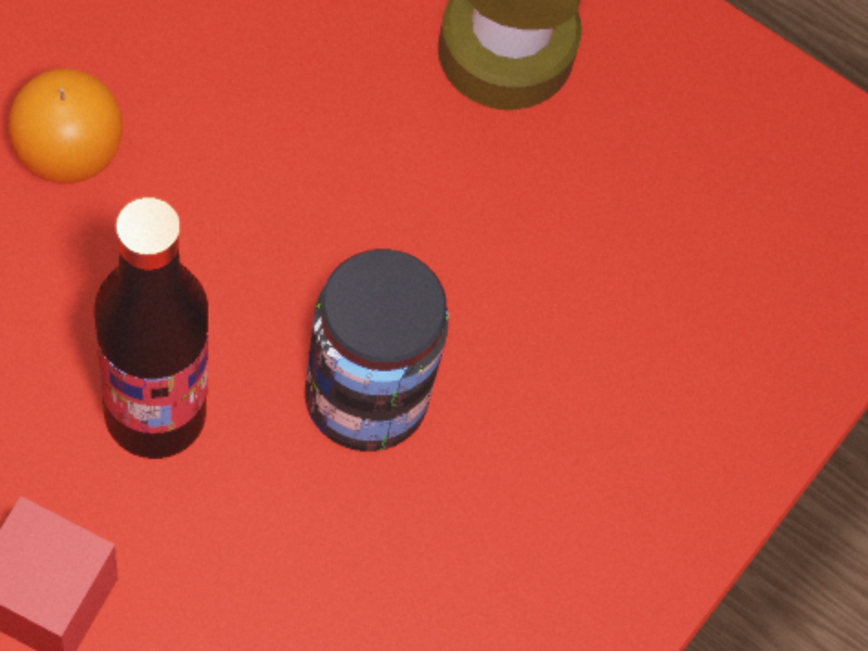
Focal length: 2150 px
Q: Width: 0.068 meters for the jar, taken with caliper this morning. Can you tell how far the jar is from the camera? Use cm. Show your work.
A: Actual size = 6.8 cm, as given
Edges: (312, 341), (439, 359)
Size in pixels = √((439 - 312)² + (359 - 341)²) = 128 px
Depth = focal length × actual size / size in pixels = 2150 × 6.8 / 128 = 114.2 cm
